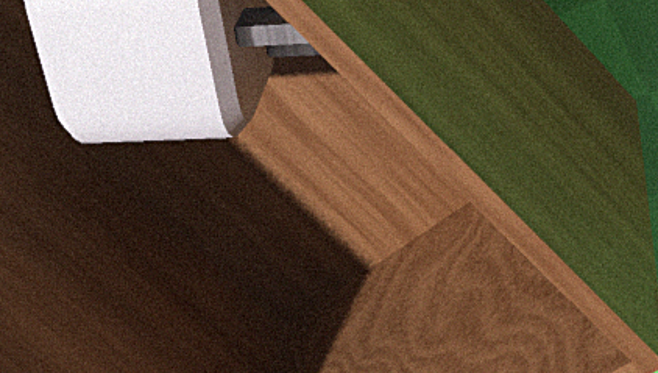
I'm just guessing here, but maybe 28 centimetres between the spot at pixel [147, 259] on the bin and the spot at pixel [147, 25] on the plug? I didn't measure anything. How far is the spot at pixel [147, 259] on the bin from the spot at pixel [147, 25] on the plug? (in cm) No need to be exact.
8 centimetres
